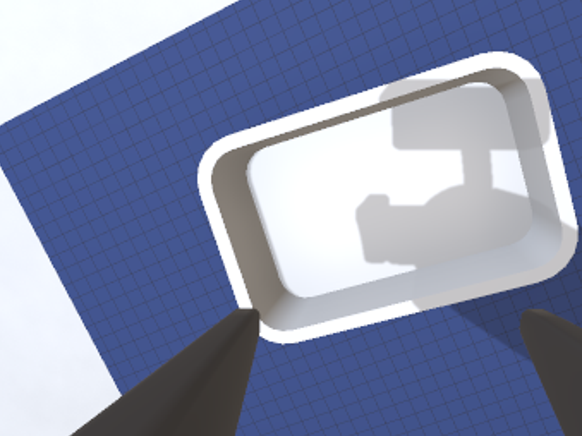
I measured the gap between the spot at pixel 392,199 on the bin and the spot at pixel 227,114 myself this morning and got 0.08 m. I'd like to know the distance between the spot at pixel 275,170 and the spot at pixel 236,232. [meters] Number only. 0.039
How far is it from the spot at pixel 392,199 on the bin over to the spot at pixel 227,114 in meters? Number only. 0.08
